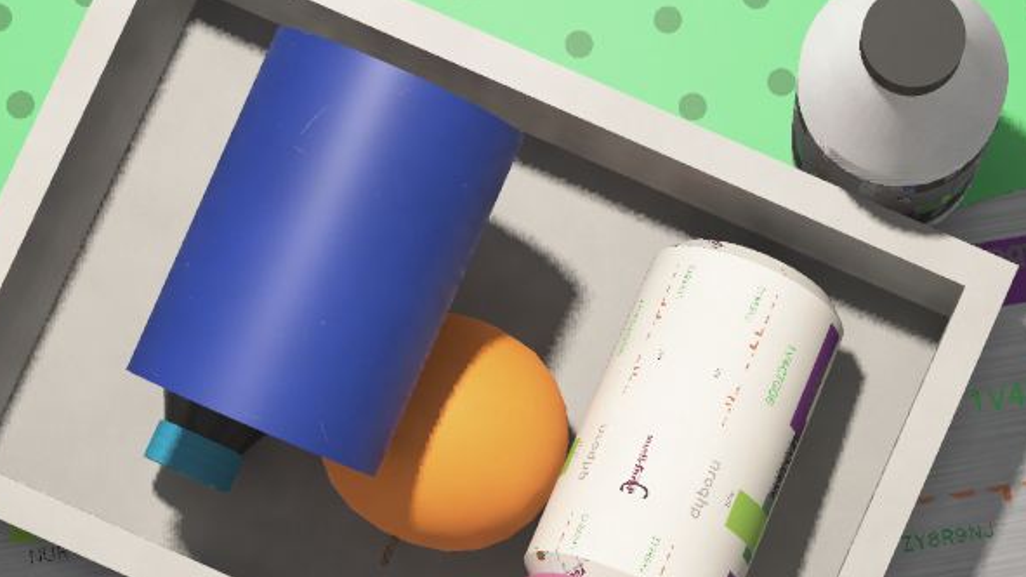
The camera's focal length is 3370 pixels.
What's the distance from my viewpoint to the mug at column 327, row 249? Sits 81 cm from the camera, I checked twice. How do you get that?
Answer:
Depth = 81.0 cm (given)
Answer: 81.0 cm
